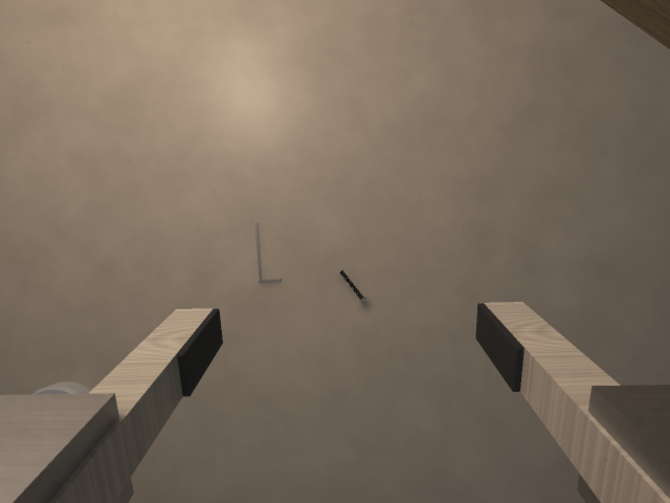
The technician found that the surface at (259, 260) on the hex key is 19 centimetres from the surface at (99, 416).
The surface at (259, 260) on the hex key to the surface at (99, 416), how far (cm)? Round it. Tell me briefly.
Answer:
19 centimetres
